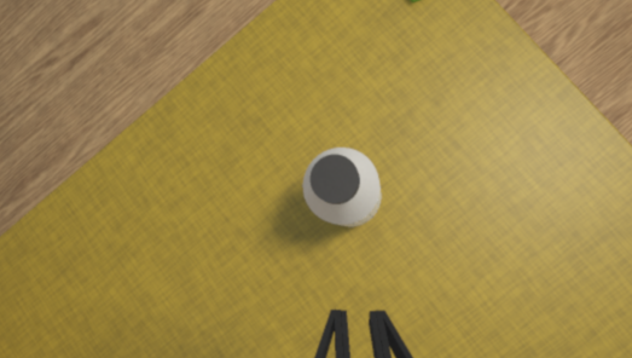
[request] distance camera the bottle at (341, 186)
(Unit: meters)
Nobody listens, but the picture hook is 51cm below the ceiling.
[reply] 0.271
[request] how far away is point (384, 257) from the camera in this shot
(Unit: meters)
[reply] 0.384
